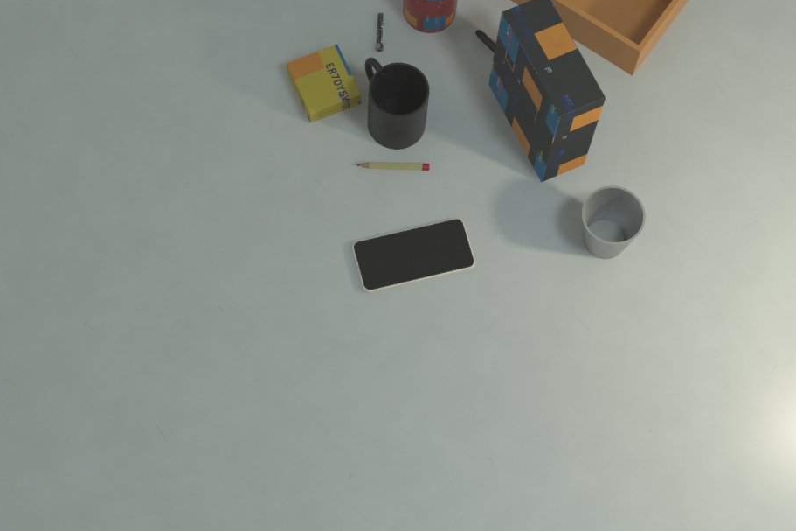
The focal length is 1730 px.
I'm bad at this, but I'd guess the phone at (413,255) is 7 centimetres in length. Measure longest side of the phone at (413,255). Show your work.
Distance ≈ 226.7 cm
Opposite edges: (357, 268), (469, 242)
Span in the image = sqrt((469 - 357)^2 + (268 - 242)^2) = 115 px
Actual span = distance * span in the image / focal length = 226.7 * 115 / 1730 = 15.1 cm
